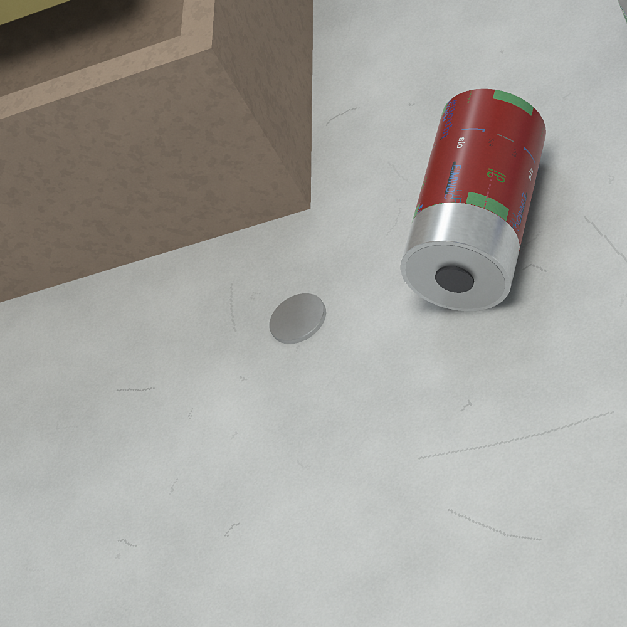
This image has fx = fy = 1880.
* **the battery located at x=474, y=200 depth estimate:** 54.6 centimeters
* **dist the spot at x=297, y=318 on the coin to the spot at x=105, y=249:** 8.5 centimeters
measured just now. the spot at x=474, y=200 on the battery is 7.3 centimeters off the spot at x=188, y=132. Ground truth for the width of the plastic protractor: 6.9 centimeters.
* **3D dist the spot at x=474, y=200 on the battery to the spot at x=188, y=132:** 7.3 centimeters
